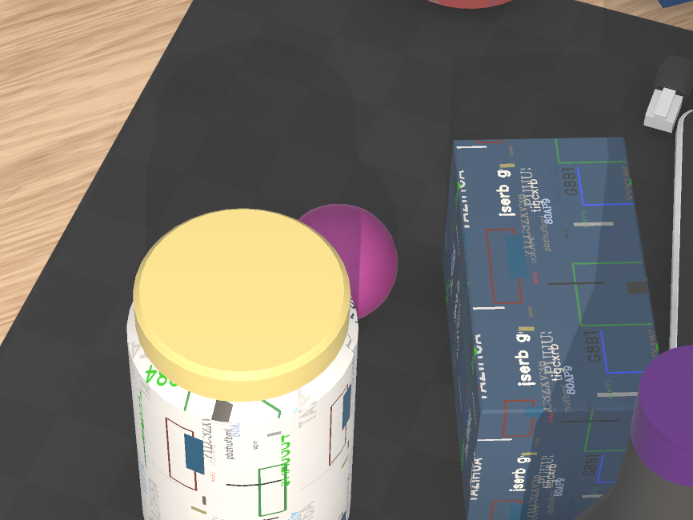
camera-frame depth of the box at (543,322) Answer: The box at (543,322) sits about 75cm away.
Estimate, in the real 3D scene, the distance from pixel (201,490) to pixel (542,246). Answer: Just about 14.9cm.
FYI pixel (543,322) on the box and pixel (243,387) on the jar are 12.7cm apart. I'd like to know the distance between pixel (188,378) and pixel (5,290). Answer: 19.2cm
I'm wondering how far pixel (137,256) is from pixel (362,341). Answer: 9.4cm
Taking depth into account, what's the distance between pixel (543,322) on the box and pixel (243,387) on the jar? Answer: It comes to 12.7cm.
